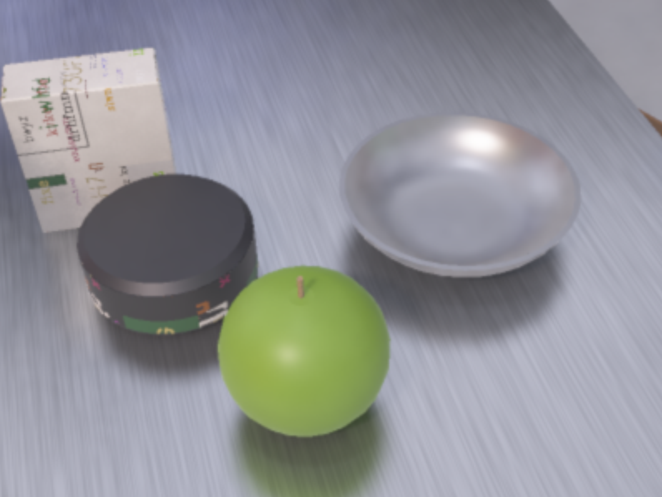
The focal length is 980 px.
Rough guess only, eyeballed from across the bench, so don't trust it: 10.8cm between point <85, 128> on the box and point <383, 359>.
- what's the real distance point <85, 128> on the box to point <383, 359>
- Roughly 19.2cm in a straight line.
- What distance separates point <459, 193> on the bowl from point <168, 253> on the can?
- roughly 16.5cm
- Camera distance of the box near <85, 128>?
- 48.1cm or so.
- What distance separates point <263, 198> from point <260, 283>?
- I get 13.8cm.
